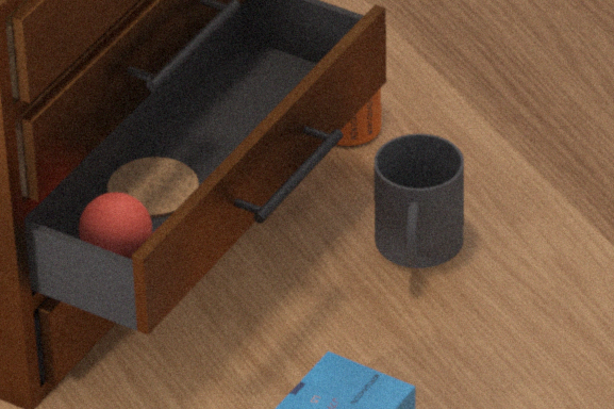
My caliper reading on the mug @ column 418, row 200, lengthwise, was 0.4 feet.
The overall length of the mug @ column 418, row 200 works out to 0.4 feet.
